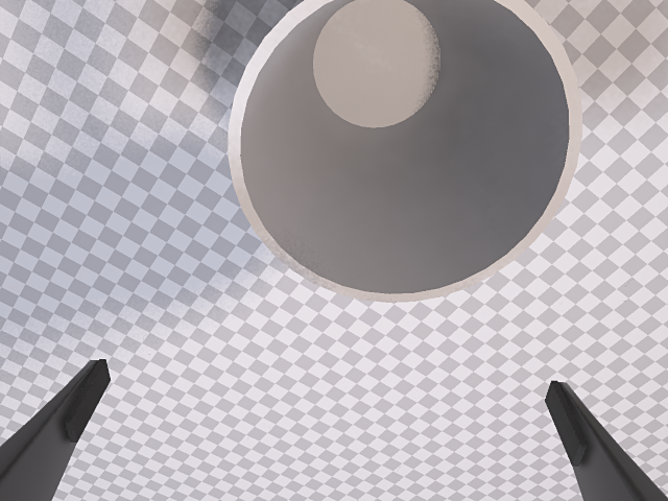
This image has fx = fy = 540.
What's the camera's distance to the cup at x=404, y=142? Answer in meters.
0.222
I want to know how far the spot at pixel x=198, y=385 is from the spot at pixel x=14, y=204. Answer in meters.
0.143
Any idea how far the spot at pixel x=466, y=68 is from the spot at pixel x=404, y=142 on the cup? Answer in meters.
0.04
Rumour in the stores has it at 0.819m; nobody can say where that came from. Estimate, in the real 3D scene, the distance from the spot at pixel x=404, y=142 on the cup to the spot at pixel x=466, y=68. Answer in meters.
0.04
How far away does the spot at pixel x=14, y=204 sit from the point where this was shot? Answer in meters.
0.265
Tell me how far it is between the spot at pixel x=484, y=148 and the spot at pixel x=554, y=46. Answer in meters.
0.059
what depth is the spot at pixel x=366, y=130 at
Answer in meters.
0.236
